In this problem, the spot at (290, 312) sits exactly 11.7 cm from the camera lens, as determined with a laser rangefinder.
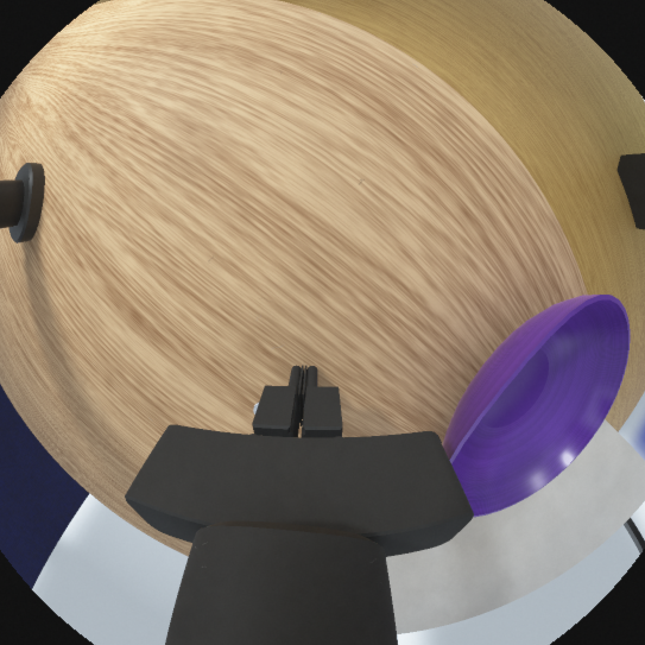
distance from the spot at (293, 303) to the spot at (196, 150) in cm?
9.5 cm
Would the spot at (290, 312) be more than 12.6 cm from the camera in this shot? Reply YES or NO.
NO
